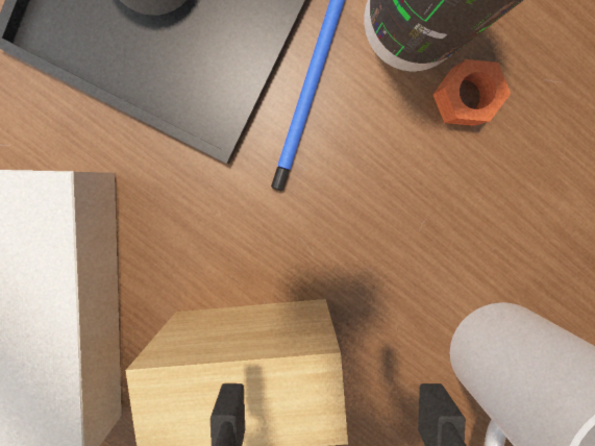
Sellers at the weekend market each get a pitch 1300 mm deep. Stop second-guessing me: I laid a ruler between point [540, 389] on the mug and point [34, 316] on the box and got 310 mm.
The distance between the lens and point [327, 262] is 286 mm.
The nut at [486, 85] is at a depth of 261 mm.
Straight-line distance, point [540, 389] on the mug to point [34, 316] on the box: 310 mm.
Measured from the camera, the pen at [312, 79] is 258 mm away.
